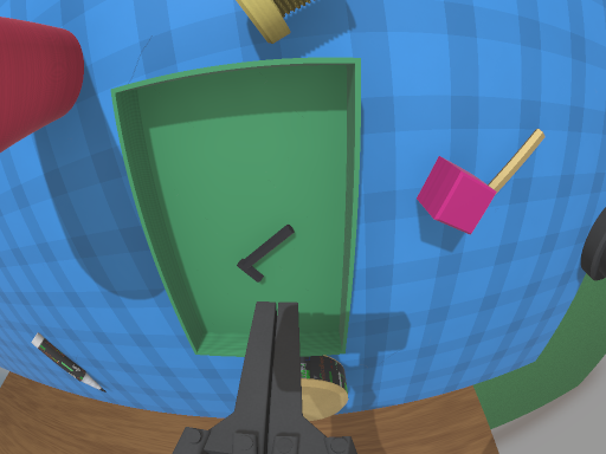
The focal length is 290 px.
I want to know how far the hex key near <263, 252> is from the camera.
16.4 cm
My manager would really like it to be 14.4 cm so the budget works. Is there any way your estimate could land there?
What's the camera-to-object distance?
16.4 cm
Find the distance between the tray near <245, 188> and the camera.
15 cm
